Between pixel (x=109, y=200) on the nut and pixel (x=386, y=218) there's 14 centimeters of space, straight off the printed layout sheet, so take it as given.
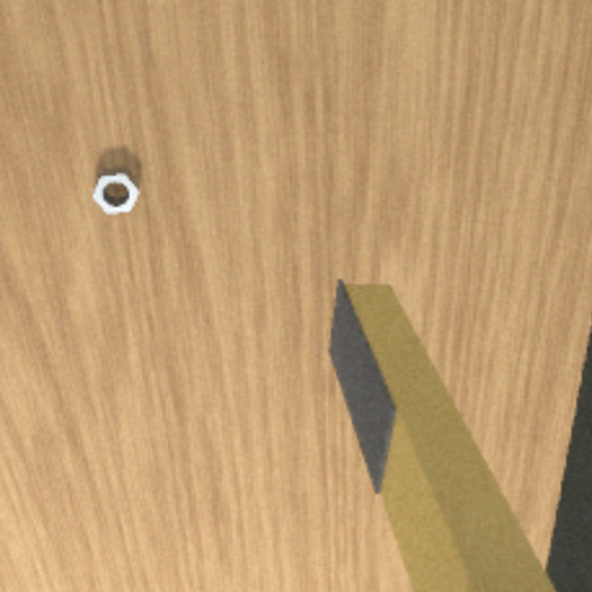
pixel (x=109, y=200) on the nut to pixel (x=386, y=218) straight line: 14 centimeters
